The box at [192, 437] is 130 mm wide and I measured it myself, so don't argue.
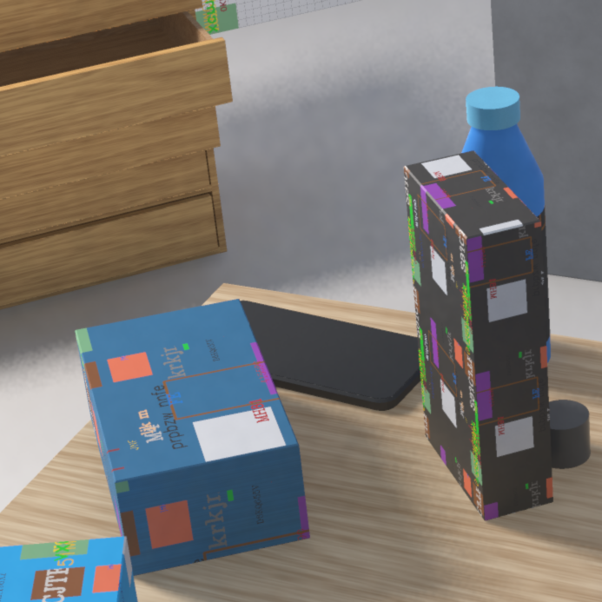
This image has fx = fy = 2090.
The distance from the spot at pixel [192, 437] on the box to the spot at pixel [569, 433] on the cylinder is 269 mm.
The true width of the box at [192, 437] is 130 mm.
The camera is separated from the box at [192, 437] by 1427 mm.
